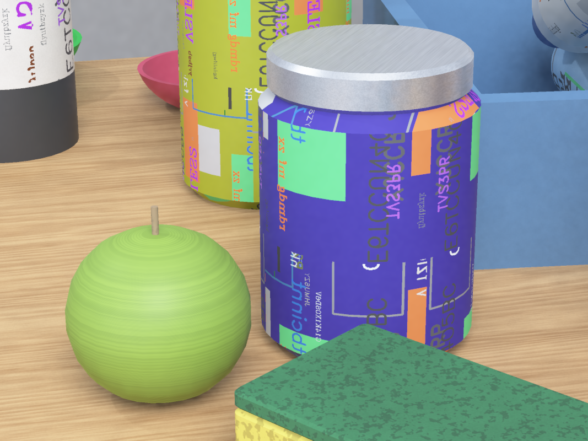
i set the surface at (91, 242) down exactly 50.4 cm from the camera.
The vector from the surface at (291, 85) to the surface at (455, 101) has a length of 4.5 cm.
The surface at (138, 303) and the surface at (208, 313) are 1.8 cm apart.
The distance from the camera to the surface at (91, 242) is 50.4 cm.
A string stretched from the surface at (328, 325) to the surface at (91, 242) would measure 13.1 cm.
